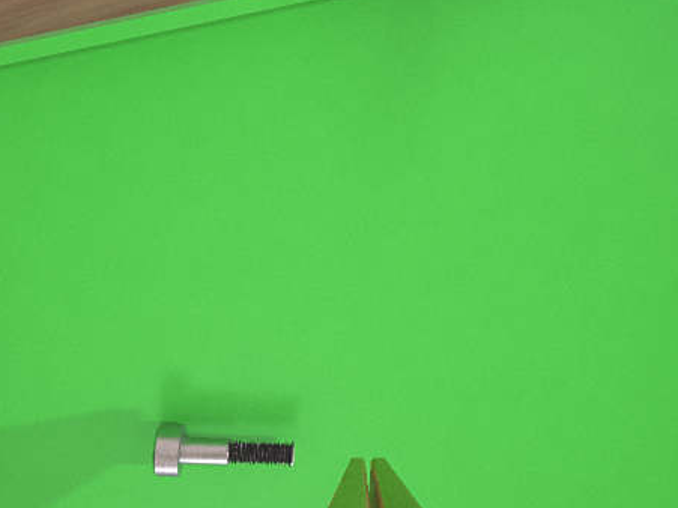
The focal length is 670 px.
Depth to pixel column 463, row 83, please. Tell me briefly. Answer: Approximately 12.2 centimeters.
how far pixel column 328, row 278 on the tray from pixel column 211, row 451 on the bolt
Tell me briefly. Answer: About 4.7 centimeters.
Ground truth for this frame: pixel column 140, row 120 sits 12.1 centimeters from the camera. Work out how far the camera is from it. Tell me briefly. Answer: Based on your figure, 12.1 centimeters.
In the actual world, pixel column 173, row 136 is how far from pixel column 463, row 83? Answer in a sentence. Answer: It comes to 5.4 centimeters.
